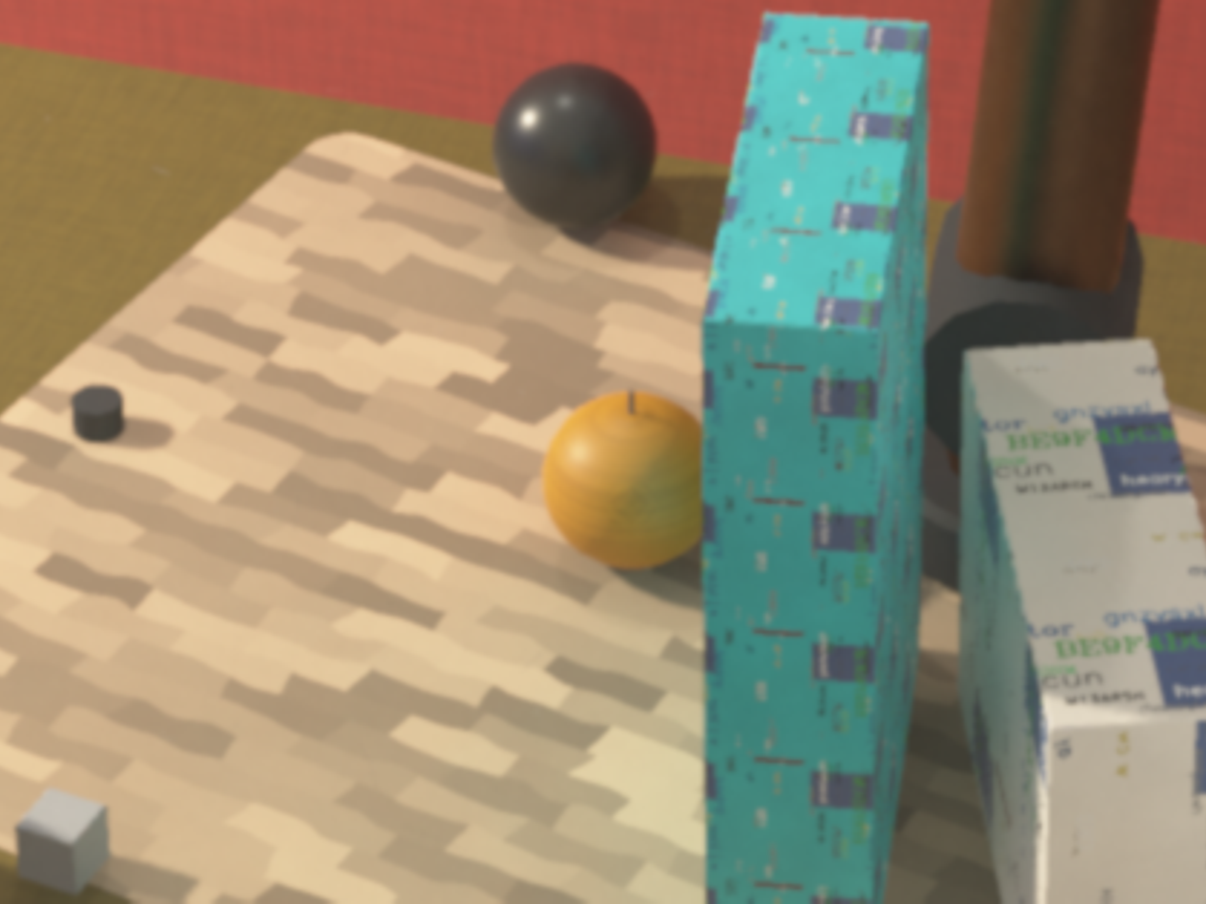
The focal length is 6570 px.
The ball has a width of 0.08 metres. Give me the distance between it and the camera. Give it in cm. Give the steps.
Physical span = 8.0 cm, as given
Opposite edges: (493, 145), (654, 145)
Span in the image = 654 - 493 = 161 px
Depth = focal length * physical span / span in the image = 6570 * 8.0 / 161 = 326.5 cm
